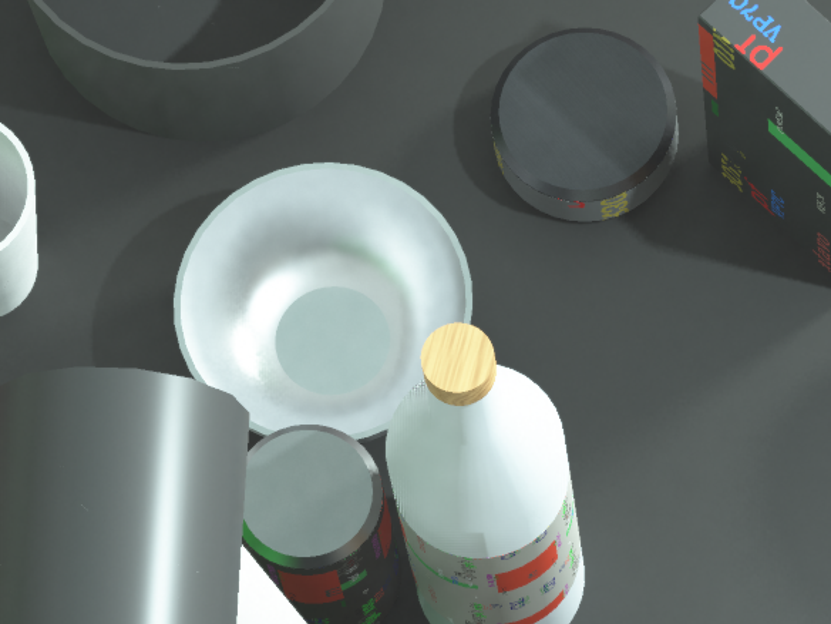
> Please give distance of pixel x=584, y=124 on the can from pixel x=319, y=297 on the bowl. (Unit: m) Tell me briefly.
I'd say 0.14 m.
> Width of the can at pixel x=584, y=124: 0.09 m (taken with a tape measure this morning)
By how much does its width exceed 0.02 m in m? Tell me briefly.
That would be 0.07 m.
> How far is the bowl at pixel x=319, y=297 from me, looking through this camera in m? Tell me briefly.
3.16 m.
